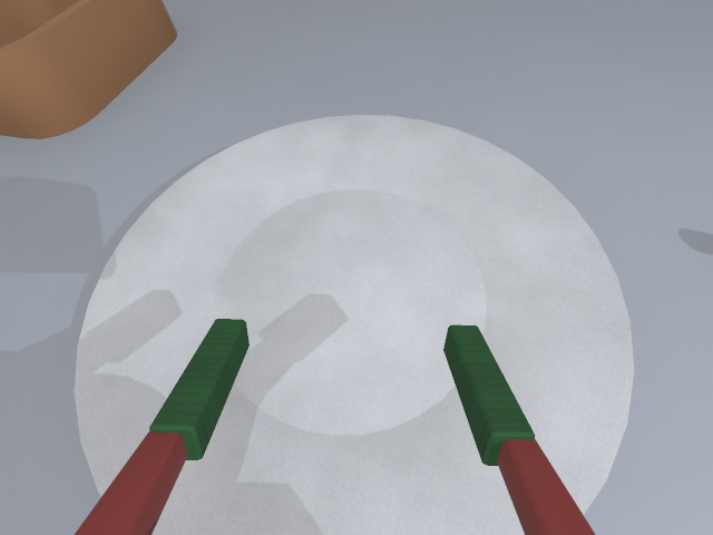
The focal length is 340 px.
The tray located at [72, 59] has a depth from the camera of 19.2 cm.
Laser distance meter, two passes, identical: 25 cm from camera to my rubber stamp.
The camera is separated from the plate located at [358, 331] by 11.9 cm.
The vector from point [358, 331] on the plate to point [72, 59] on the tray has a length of 22.8 cm.
